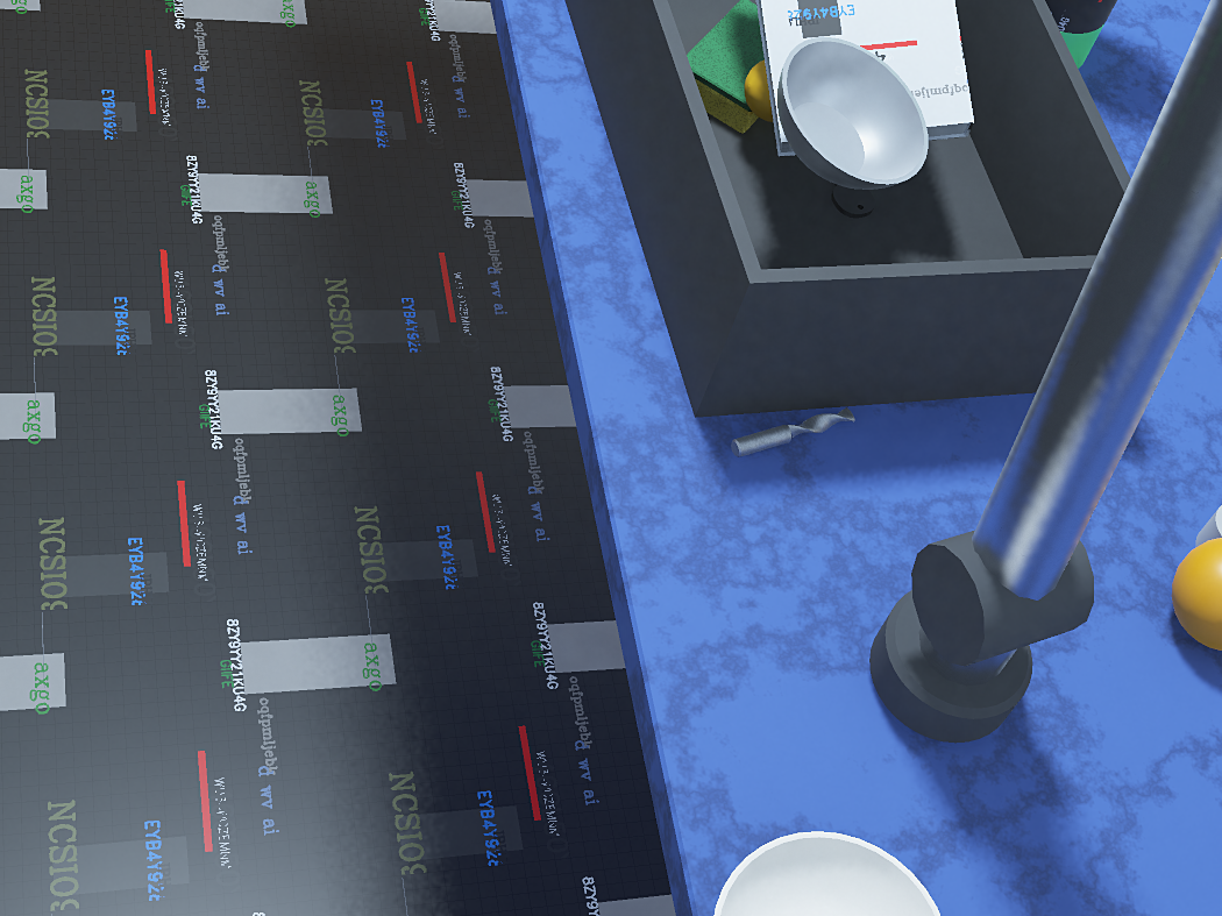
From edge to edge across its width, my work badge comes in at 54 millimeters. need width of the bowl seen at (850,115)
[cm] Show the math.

Distance ≈ 115.8 cm
Endpoints: (788, 56), (909, 177)
Apparent span = √((909 - 788)² + (177 - 56)²) = 171 px
Focal length ≈ 2000 px
Physical span = distance · apparent span / focal length = 115.8 · 171 / 2000 = 9.9 cm
